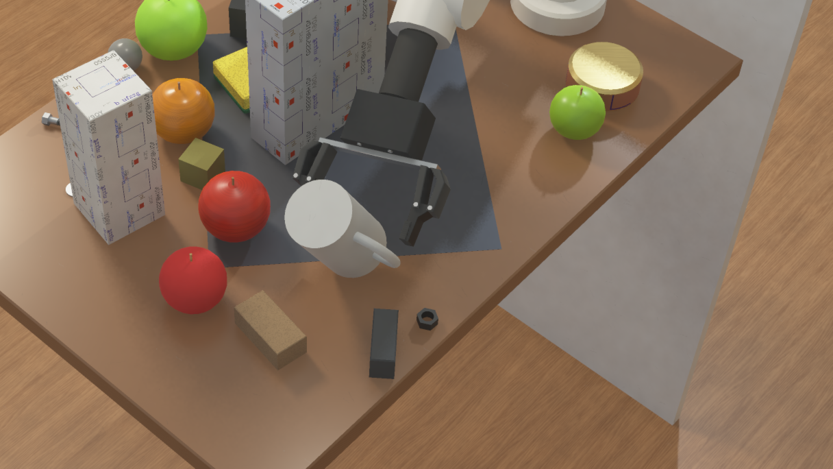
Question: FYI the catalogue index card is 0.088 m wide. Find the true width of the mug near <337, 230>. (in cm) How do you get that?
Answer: Distance from the camera ≈ 153.2 cm
Edge pixels: (318, 259), (365, 209)
Size in the image = sqrt((365 - 318)^2 + (259 - 209)^2) = 69 px
Focal length ≈ 1580 px
Physical size = distance from the camera * size in the image / focal length = 153.2 * 69 / 1580 = 6.7 cm
